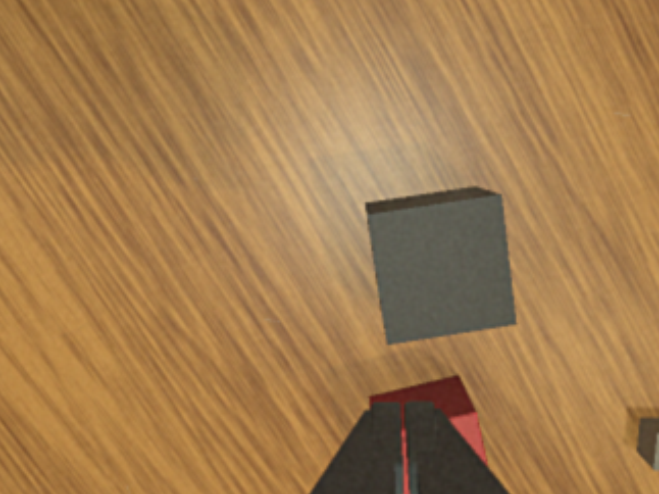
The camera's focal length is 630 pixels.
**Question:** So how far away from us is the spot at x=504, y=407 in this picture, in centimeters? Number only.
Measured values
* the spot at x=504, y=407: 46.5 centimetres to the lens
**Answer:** 46.5

